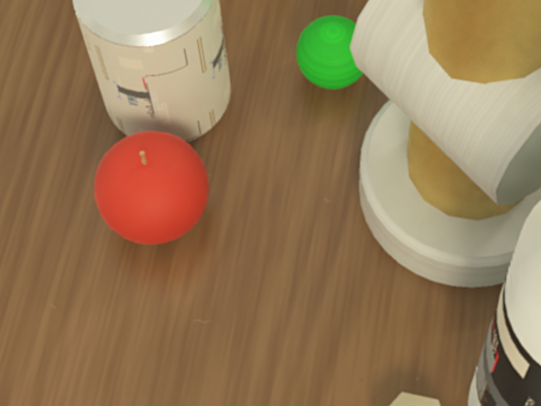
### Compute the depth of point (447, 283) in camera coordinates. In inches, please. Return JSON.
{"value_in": 25}

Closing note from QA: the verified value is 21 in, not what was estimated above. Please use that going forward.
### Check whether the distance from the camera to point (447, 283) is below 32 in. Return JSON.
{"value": true}

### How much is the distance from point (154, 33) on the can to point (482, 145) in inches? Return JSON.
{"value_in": 6}

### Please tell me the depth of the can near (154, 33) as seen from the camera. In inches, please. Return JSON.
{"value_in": 20}

